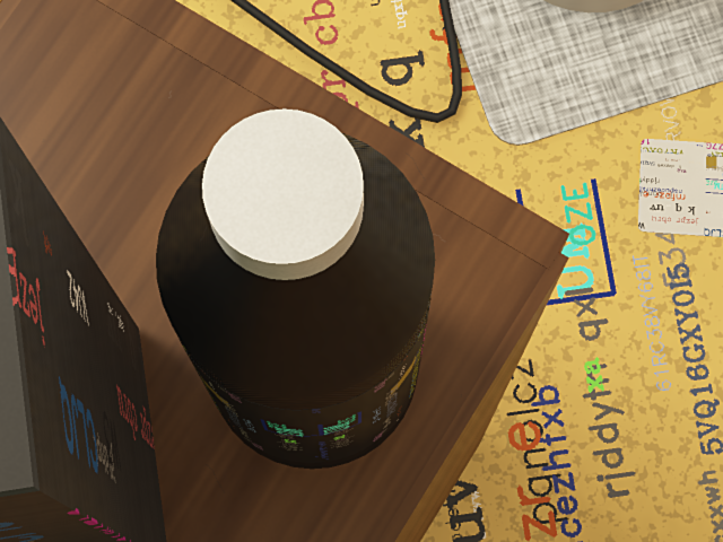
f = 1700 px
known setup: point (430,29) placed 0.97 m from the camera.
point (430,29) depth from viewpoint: 0.97 m
